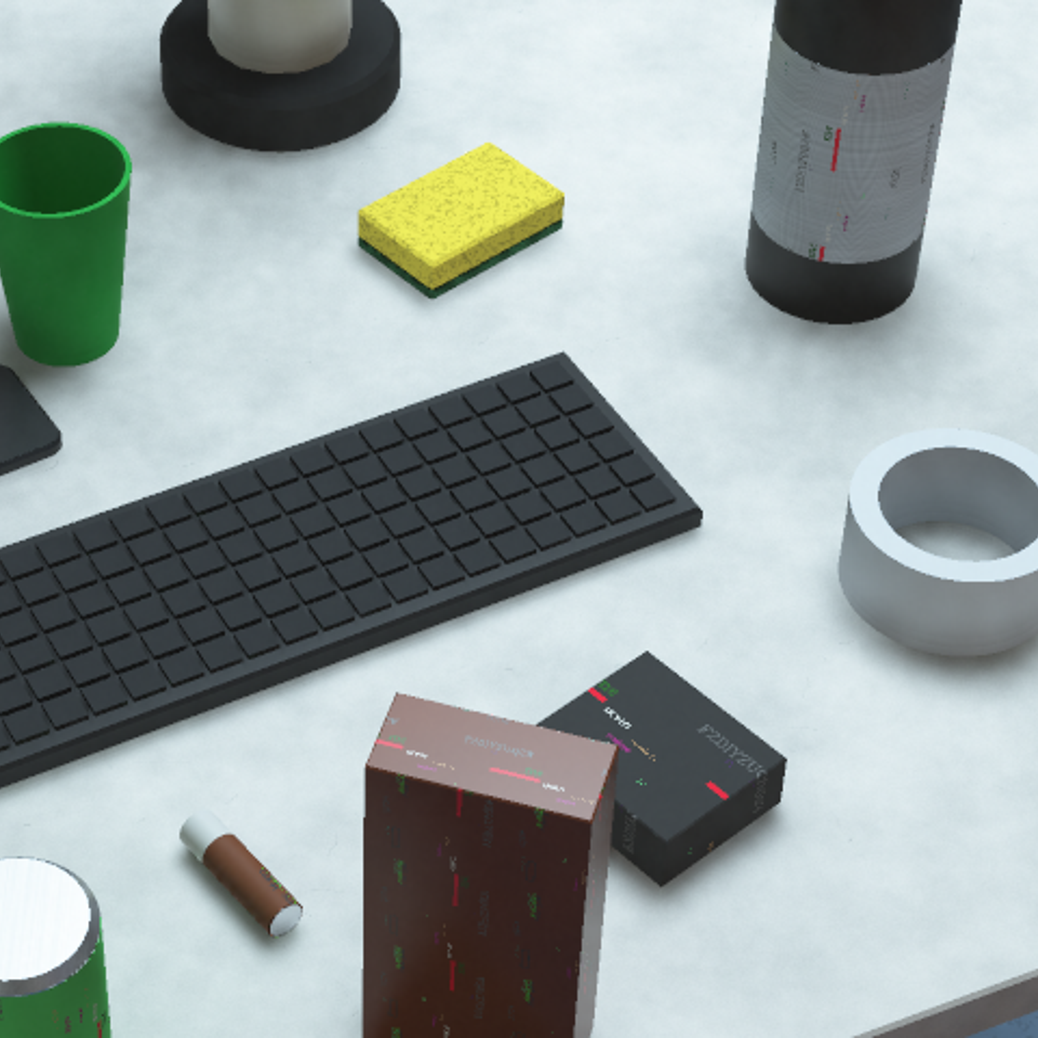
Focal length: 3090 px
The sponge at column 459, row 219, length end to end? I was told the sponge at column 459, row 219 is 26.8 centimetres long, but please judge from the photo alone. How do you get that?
Distance from the camera: about 161.8 cm
Edge pixels: (381, 263), (540, 175)
Size in pixels = sqrt((540 - 381)^2 + (263 - 175)^2) = 182 px
Real size = distance from the camera * size in pixels / focal length = 161.8 * 182 / 3090 = 9.5 cm
